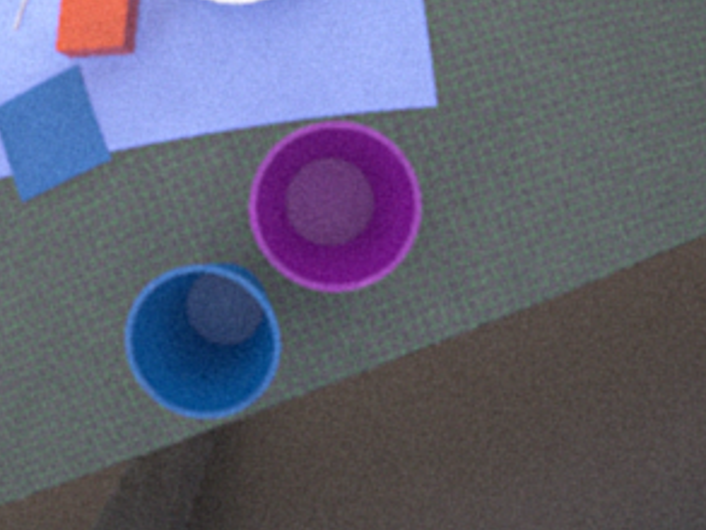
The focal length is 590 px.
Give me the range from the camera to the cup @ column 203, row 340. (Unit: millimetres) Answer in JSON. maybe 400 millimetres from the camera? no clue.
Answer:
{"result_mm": 383}
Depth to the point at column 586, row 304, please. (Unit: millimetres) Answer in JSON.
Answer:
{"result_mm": 851}
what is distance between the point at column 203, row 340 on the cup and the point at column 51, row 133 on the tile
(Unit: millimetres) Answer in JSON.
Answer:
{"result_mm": 177}
